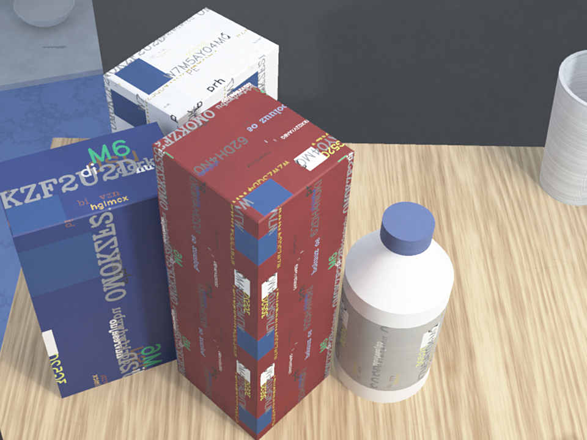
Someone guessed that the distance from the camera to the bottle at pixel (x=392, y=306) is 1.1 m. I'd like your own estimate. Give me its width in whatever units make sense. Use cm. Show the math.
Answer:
Depth ≈ 54.3 cm
Edge pixels: (341, 288), (444, 315)
Apparent size = √((444 - 341)² + (315 - 288)²) = 106 px
Focal length ≈ 900 px
Actual size = depth · apparent size / focal length = 54.3 · 106 / 900 = 6.4 cm
